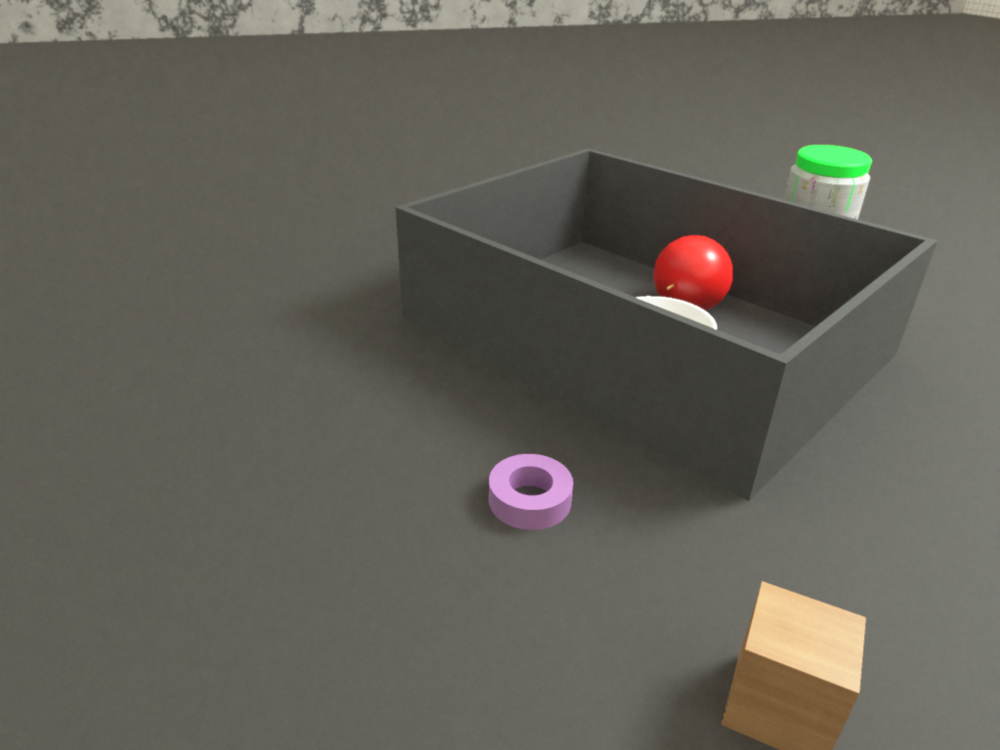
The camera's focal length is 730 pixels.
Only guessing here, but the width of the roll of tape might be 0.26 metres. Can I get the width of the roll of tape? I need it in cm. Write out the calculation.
Distance from the camera: about 51.3 cm
Edge pixels: (489, 492), (571, 492)
Apparent size = 571 - 489 = 82 px
Real size = distance from the camera * apparent size / focal length = 51.3 * 82 / 730 = 5.8 cm
